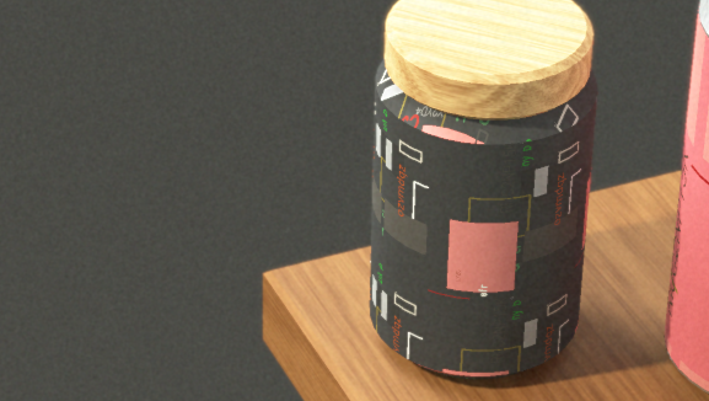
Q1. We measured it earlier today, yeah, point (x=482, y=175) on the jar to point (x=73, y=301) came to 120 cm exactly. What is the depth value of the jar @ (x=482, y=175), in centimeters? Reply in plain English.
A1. The depth is 75.1 centimeters.

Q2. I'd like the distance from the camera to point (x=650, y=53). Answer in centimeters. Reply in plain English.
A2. 222.3 centimeters from the camera.

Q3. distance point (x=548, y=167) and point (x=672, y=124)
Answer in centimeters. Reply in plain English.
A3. Straight line: 139.3 centimeters.

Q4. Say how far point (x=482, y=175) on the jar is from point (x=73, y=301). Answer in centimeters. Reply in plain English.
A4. Straight line: 120 centimeters.

